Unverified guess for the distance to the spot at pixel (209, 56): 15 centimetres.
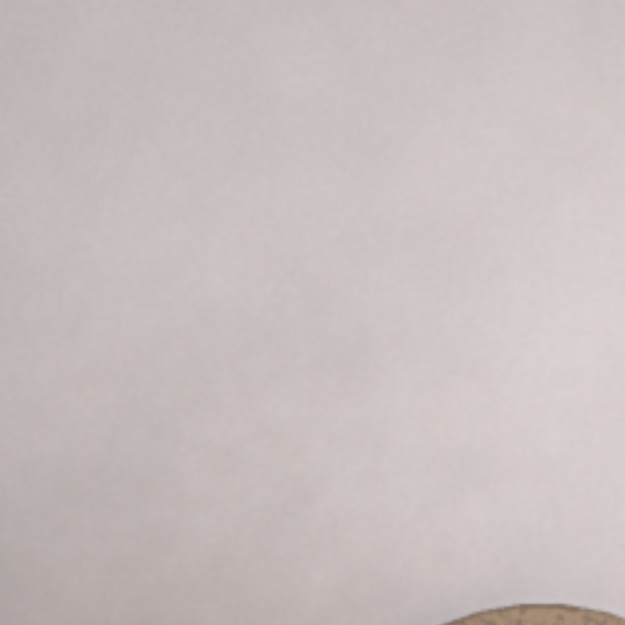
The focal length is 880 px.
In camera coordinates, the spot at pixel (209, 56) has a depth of 20 centimetres.
